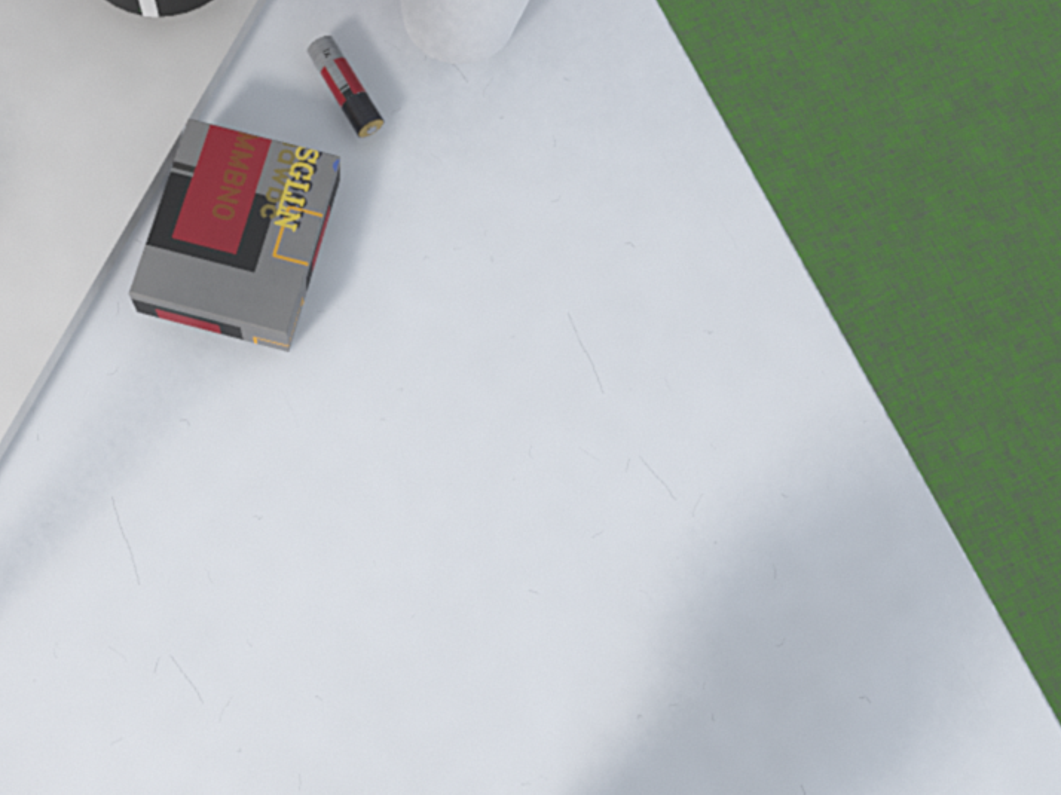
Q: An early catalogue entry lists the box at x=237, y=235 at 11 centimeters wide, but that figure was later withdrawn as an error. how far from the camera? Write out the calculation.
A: Actual size: about 7.2 cm
Endpoints: (157, 210), (315, 257)
Size in the image = sqrt((315 - 157)^2 + (257 - 210)^2) = 165 px
Focal length: about 1300 px
Depth = focal length * actual size / size in the image = 1300 * 7.2 / 165 = 56.7 cm
